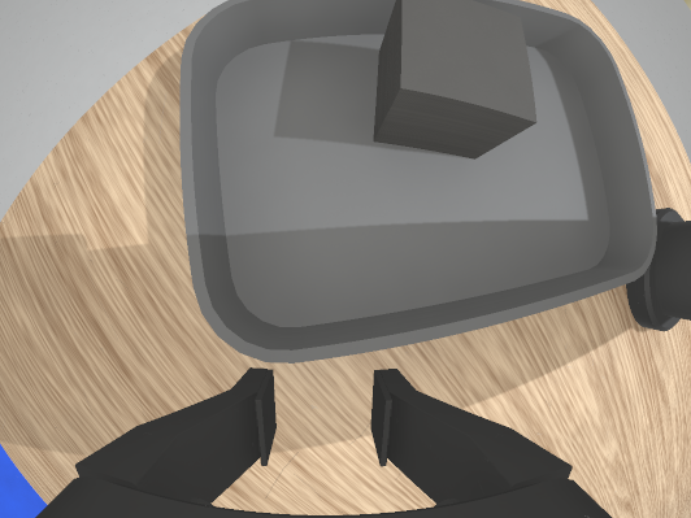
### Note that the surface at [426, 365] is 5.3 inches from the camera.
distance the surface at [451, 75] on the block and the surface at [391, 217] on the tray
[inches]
2.4 inches

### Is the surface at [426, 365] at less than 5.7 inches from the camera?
Yes

